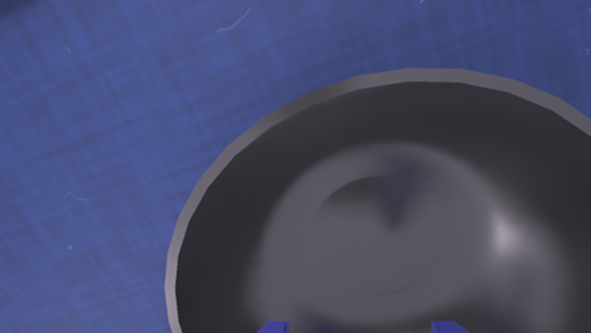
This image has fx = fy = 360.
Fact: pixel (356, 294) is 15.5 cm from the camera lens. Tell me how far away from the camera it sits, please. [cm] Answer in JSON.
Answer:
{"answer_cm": 15.5}
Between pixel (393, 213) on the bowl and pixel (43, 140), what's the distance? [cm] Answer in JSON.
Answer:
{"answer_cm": 14.2}
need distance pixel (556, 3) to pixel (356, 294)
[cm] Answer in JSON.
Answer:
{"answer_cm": 12.9}
